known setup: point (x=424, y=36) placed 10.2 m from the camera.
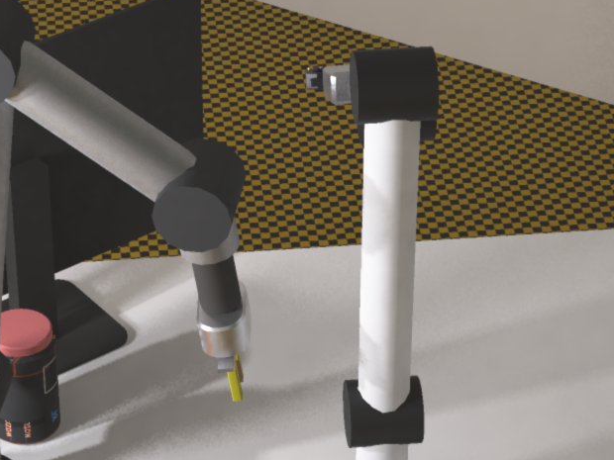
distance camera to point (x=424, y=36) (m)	10.2
